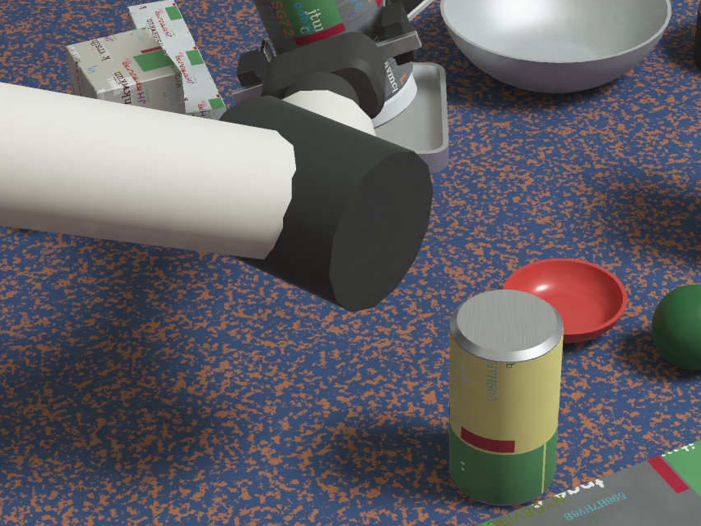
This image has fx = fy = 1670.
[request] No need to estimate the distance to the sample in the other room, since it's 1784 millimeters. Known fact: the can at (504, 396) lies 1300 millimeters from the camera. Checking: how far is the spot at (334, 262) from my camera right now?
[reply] The spot at (334, 262) sits 1220 millimeters from the camera.
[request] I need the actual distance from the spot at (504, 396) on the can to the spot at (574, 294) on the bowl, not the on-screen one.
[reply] The 3D distance between the spot at (504, 396) on the can and the spot at (574, 294) on the bowl comes to 315 millimeters.
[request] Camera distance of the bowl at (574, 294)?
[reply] The distance between the lens and the bowl at (574, 294) is 1592 millimeters.
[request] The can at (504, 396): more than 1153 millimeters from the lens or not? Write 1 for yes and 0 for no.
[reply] 1
